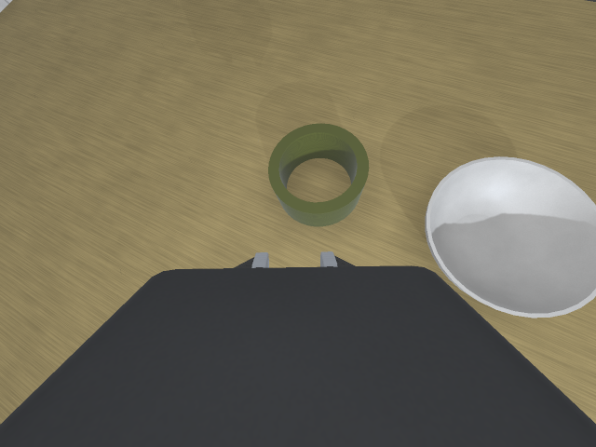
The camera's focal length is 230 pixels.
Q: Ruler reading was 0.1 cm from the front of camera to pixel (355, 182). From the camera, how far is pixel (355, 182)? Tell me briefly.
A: That 0.1 cm doesn't fit this picture. I'd estimate 21.1 cm.
